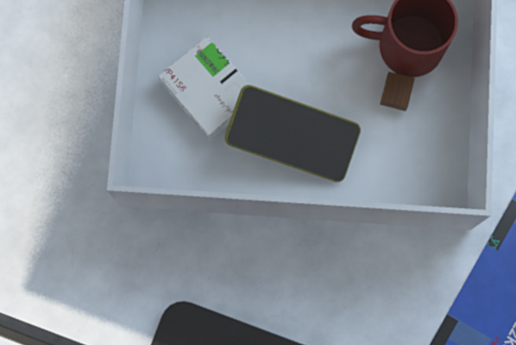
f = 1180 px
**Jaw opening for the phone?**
0.07 m

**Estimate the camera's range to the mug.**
1.38 m

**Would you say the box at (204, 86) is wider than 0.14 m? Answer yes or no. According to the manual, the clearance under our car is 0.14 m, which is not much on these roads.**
no

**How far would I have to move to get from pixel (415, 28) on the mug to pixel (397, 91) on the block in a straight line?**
0.08 m

